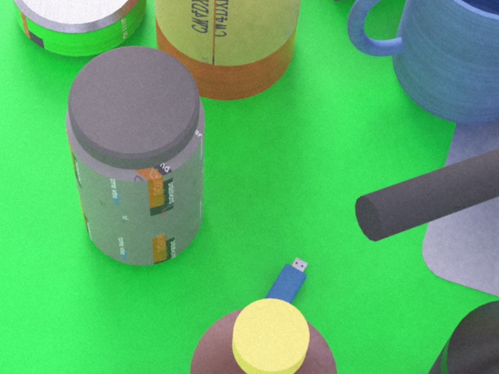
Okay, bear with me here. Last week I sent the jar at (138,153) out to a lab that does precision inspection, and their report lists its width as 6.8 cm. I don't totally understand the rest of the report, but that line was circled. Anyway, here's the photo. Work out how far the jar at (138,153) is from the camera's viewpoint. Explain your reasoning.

Actual size ≈ 6.8 cm (as stated)
Endpoints: (70, 154), (204, 157)
Size in pixels = sqrt((204 - 70)^2 + (157 - 154)^2) = 134 px
Focal length ≈ 1140 px
Depth = focal length * actual size / size in pixels = 1140 * 6.8 / 134 = 57.9 cm
